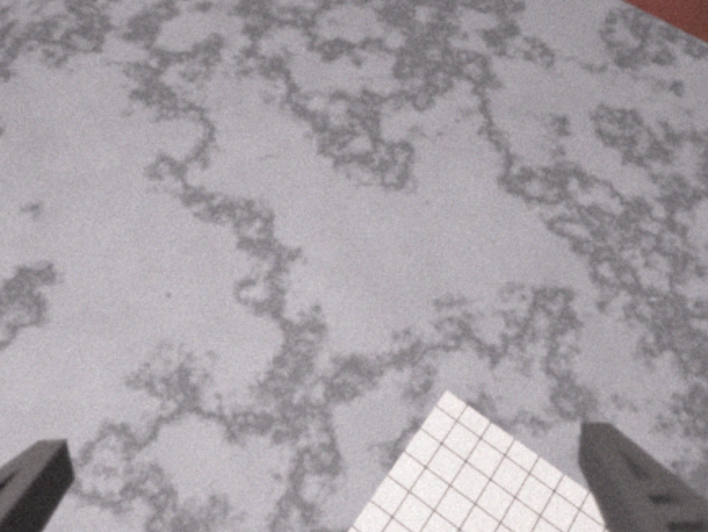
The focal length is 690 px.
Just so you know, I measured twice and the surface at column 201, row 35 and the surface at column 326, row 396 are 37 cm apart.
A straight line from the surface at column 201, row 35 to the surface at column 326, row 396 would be 37 cm long.
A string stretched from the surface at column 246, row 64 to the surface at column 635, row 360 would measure 42.9 cm.
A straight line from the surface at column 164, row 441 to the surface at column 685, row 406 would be 39.1 cm long.
